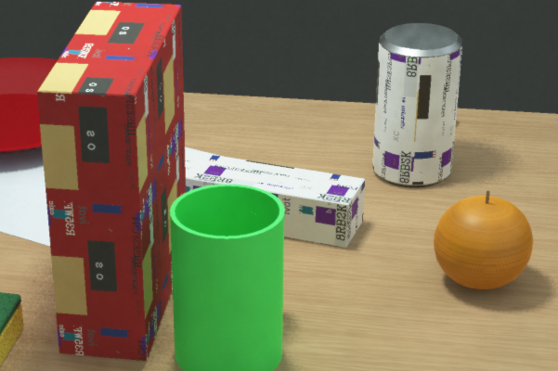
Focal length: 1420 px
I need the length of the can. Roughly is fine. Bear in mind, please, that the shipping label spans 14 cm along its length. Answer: 13 cm.
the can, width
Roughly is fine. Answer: 6 cm.
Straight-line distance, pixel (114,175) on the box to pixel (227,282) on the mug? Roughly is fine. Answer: 10 cm.
